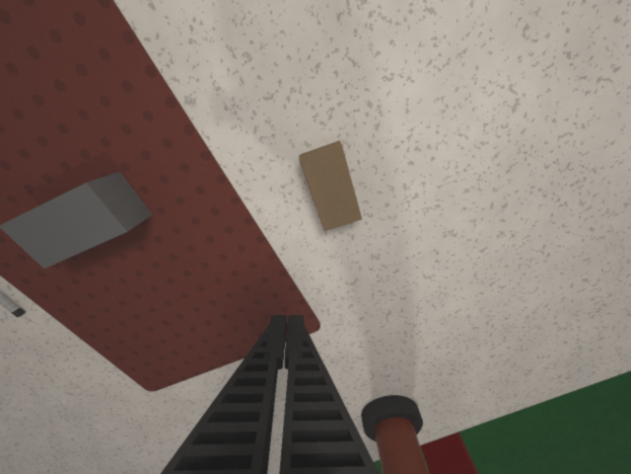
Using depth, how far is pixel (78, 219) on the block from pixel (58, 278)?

12.5 cm

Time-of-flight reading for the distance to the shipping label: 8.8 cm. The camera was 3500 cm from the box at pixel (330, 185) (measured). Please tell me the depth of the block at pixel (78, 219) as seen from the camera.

20.5 cm

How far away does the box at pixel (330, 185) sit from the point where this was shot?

I think there's been a mix-up: it looks like 21.7 cm, not 3500 cm.

